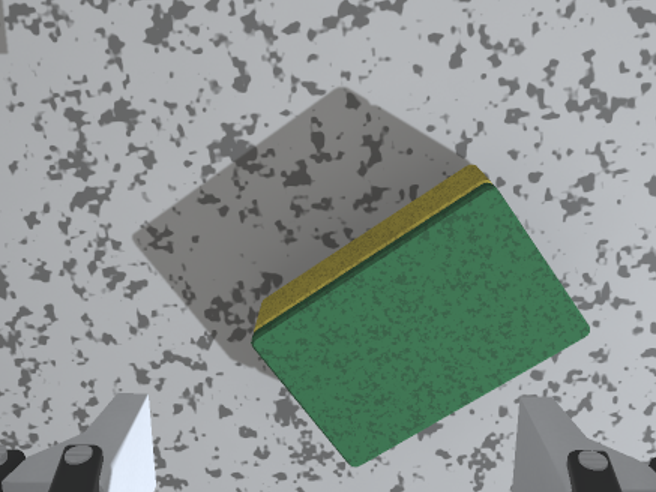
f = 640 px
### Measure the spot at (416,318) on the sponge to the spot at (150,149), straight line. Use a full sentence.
Taking depth into account, the spot at (416,318) on the sponge and the spot at (150,149) are 10.7 cm apart.

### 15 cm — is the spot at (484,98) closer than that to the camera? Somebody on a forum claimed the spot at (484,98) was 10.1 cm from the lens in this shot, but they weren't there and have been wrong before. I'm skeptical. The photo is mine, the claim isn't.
Nope.

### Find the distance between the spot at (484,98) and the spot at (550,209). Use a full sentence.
The distance from the spot at (484,98) to the spot at (550,209) is 4.6 cm.

